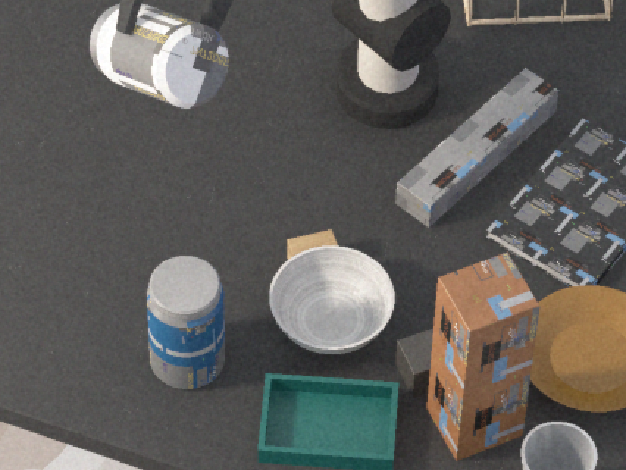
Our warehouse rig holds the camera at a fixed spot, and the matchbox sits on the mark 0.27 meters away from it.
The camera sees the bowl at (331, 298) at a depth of 2.9 meters.
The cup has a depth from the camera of 2.8 meters.
